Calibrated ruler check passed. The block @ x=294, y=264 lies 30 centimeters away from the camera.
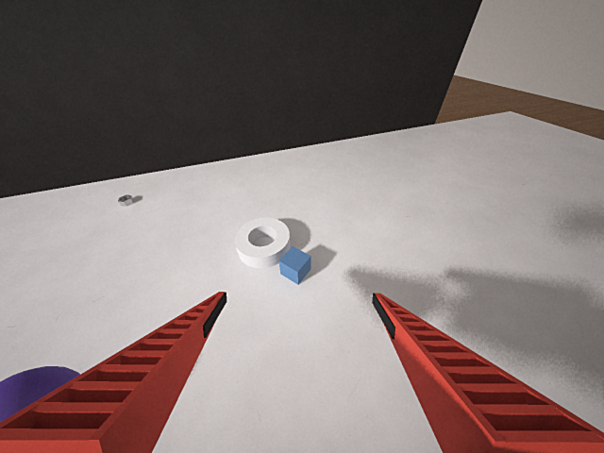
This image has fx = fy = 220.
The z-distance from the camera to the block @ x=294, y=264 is 30 centimeters.
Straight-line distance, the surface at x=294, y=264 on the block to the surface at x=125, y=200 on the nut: 39 centimeters.
